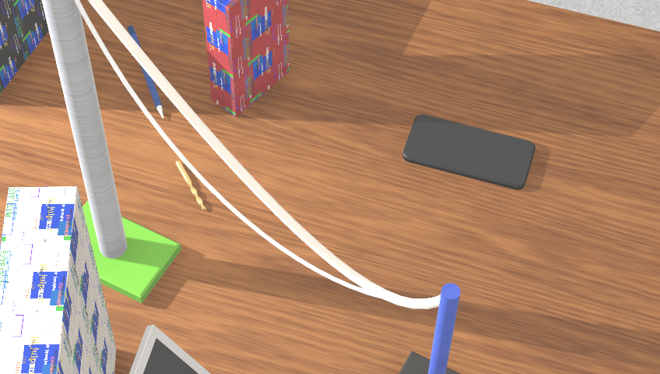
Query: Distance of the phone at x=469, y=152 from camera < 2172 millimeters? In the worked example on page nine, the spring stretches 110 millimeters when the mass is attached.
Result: Yep
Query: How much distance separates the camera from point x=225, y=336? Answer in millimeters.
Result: Approx. 1323 millimeters
